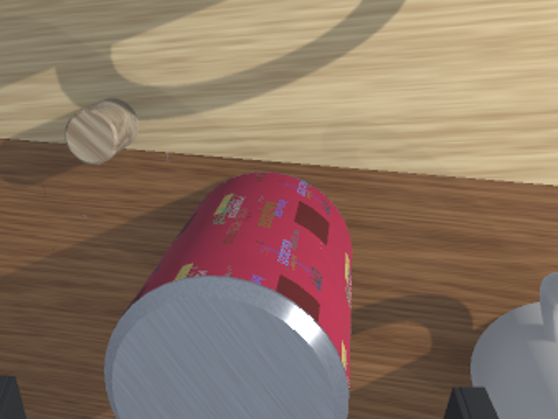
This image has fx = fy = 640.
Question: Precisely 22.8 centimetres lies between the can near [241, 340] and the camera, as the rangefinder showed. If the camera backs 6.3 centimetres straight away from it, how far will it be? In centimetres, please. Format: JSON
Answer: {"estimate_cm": 29.1}

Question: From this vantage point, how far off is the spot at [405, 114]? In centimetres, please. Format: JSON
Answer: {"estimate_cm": 33.3}

